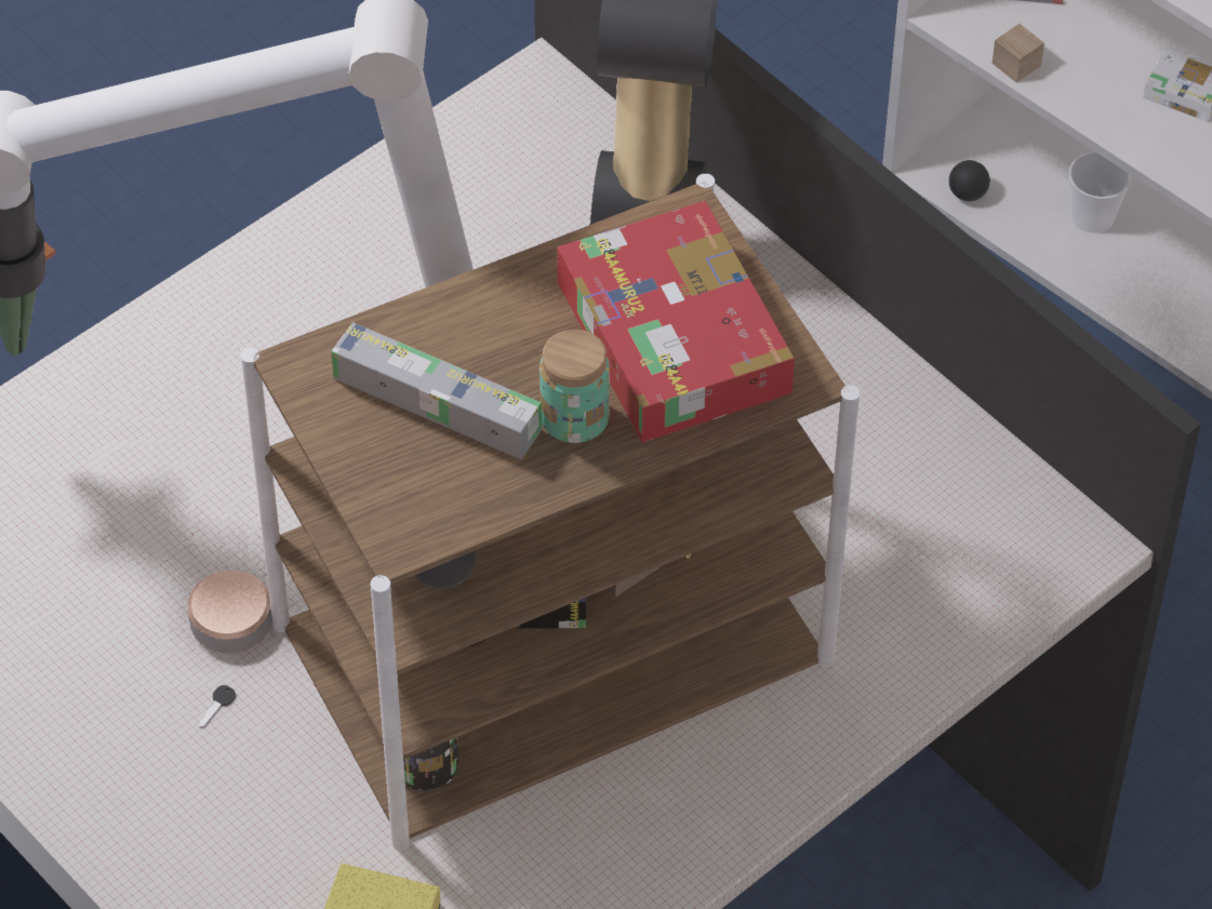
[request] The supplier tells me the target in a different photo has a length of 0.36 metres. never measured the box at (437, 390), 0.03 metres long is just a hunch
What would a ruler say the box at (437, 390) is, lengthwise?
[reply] 0.21 metres.
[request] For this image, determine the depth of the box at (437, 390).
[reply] 3.43 metres.
